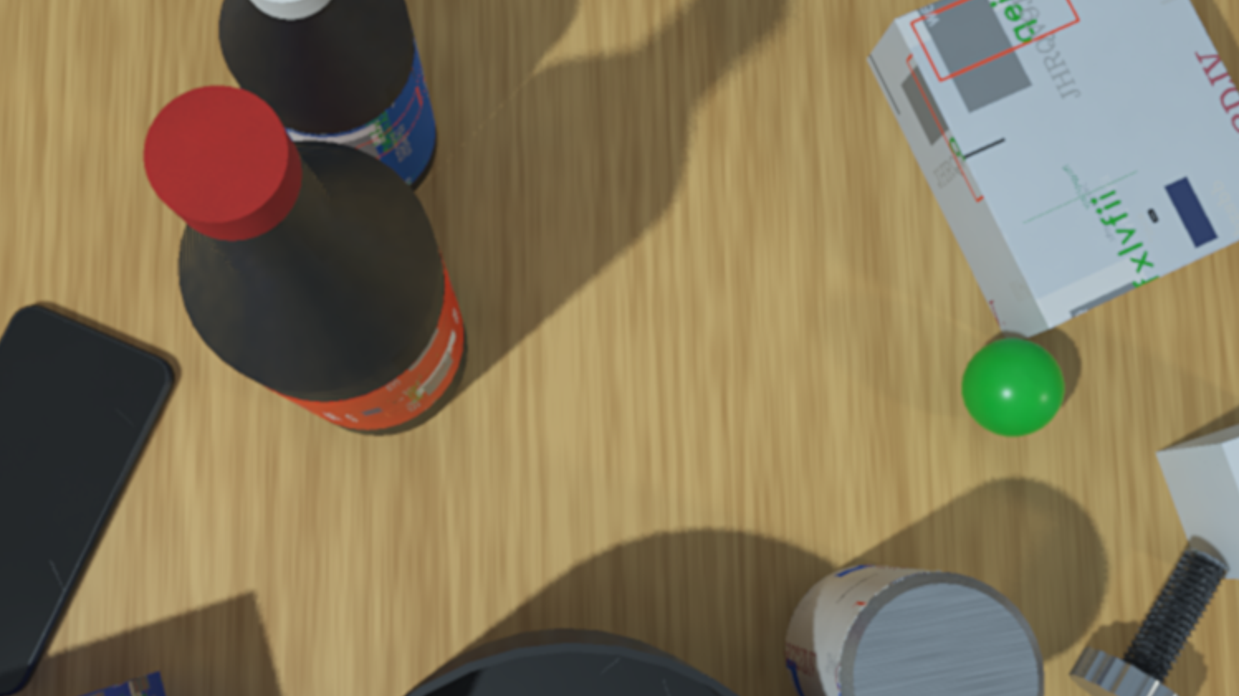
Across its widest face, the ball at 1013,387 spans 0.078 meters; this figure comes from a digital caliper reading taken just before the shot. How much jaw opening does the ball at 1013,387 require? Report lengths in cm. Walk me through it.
Physical span ≈ 7.8 cm (from the question)
So the width is 7.8 cm.
